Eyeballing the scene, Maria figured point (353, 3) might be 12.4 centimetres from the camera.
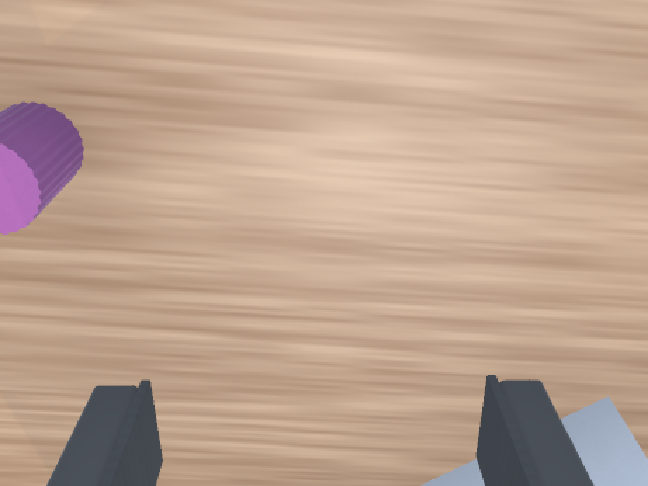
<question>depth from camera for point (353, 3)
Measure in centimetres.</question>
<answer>10.9 cm</answer>
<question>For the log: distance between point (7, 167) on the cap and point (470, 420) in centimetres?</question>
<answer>11.9 cm</answer>
